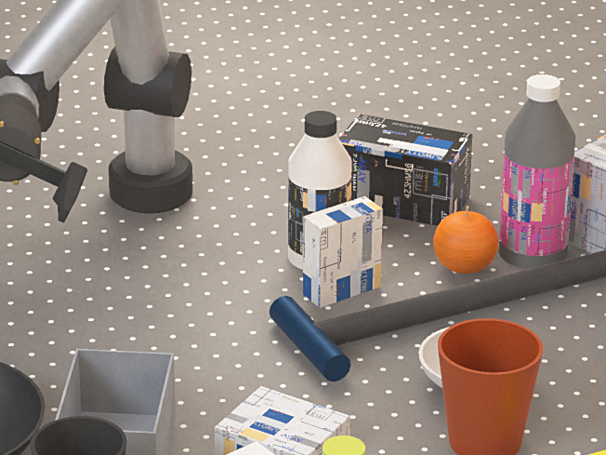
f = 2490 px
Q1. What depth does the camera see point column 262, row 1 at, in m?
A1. 2.86

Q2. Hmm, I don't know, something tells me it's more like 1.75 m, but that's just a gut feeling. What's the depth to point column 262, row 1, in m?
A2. 2.86

